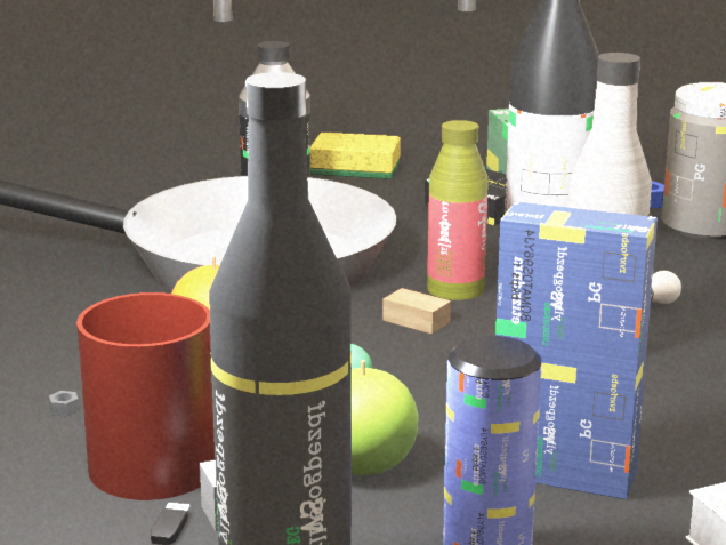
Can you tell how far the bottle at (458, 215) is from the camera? roughly 124 centimetres
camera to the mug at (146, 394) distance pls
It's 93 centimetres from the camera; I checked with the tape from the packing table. 93 centimetres
